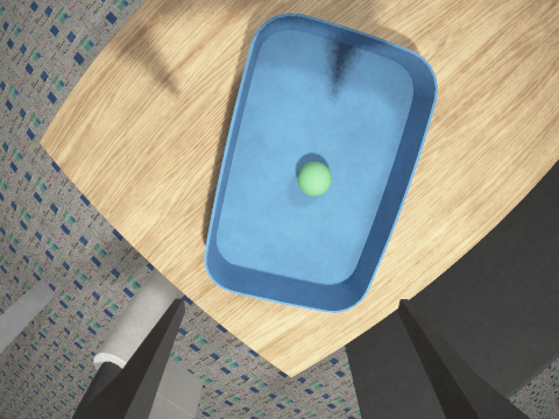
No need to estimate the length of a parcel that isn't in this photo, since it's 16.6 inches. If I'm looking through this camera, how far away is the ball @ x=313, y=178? That's 13.5 inches.
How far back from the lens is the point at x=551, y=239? Its depth is about 21 inches.
